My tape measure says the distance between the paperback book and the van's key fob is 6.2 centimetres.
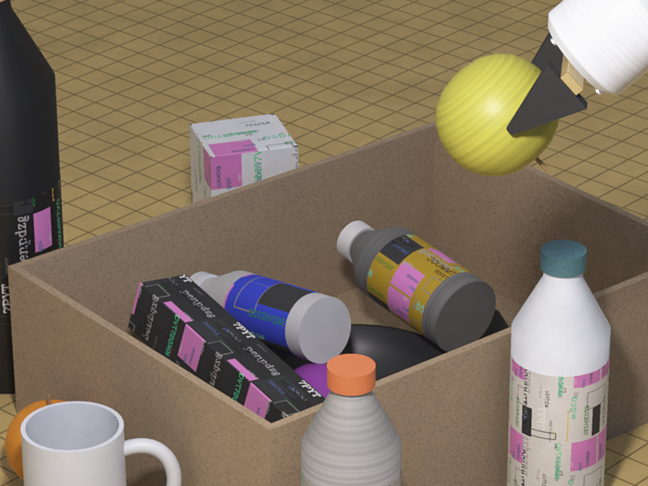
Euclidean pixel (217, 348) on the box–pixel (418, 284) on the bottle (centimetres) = 17
